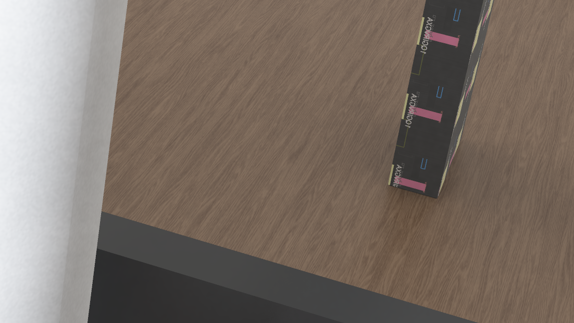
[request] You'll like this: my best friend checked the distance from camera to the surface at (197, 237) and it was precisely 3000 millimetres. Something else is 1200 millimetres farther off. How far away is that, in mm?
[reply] 4200 millimetres
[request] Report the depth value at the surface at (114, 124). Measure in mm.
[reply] 3394 millimetres
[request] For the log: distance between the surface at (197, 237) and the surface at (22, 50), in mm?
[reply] 2732 millimetres
